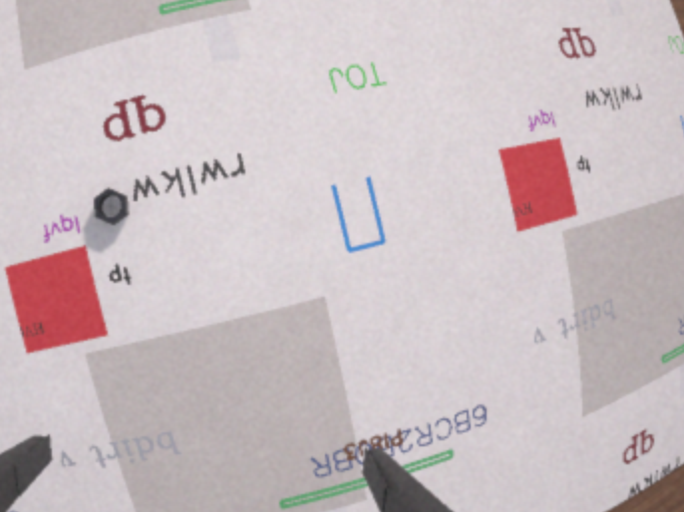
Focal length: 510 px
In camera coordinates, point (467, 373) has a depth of 168 mm.
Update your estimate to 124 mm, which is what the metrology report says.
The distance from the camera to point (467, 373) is 124 mm.
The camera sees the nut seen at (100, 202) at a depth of 101 mm.
